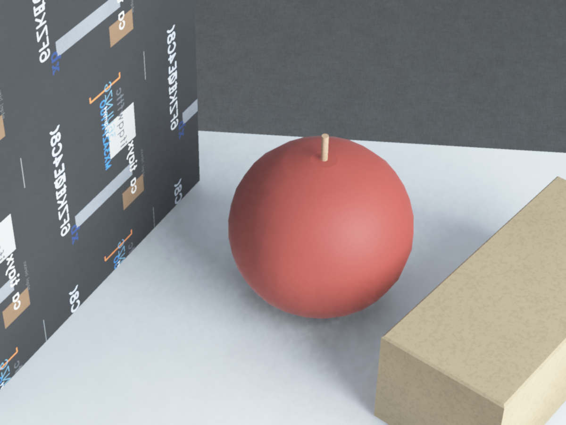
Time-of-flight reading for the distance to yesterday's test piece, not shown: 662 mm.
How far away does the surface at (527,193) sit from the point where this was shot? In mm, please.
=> approximately 543 mm
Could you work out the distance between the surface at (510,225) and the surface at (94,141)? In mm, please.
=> approximately 152 mm
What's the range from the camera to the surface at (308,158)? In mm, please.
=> approximately 456 mm
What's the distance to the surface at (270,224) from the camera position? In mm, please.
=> approximately 447 mm
